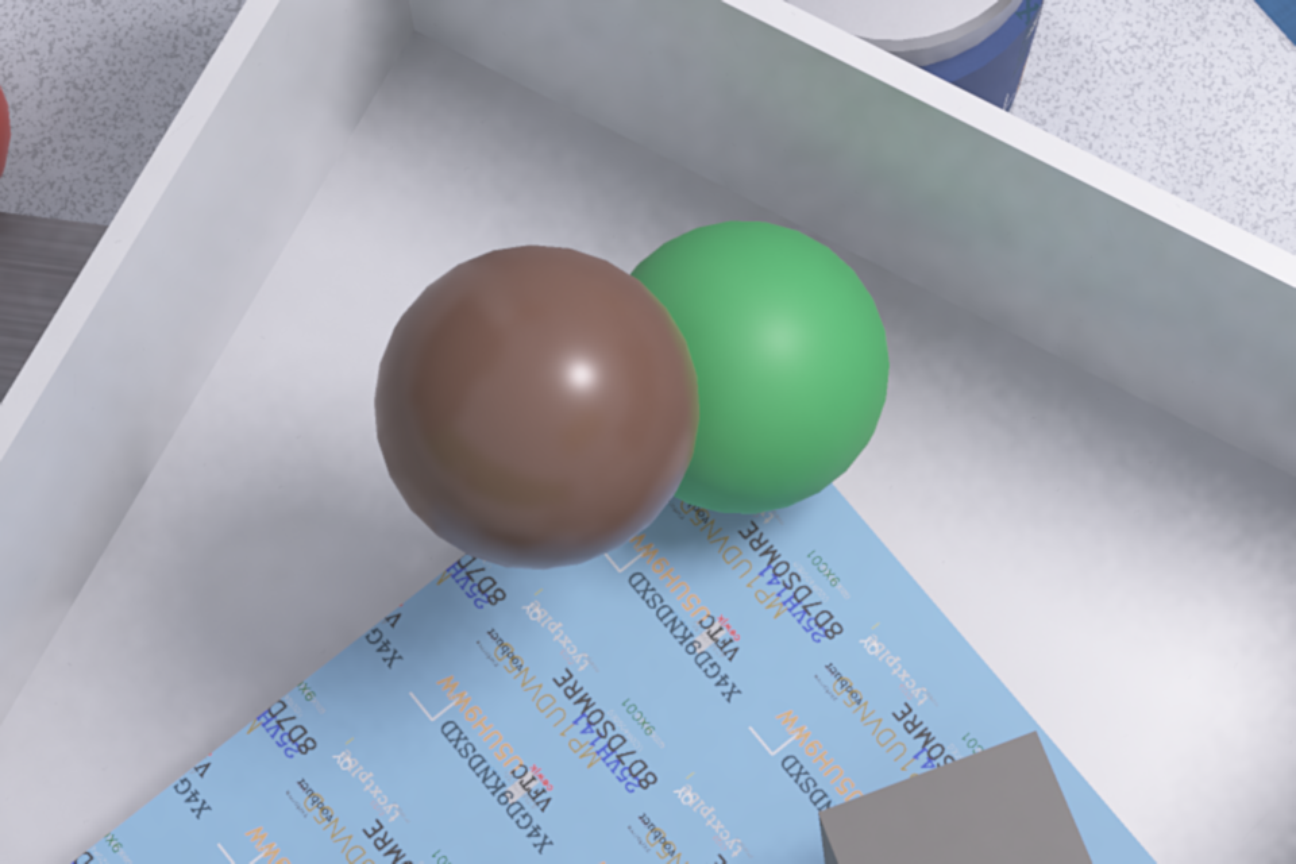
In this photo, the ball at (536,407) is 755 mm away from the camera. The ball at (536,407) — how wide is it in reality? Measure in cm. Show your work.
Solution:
Depth = 75.5 cm (your figure)
Edges: (374, 407), (698, 407)
Size in pixels = 698 - 374 = 324 px
Focal length ≈ 3590 px
Actual size = depth * size in pixels / focal length = 75.5 * 324 / 3590 = 6.8 cm
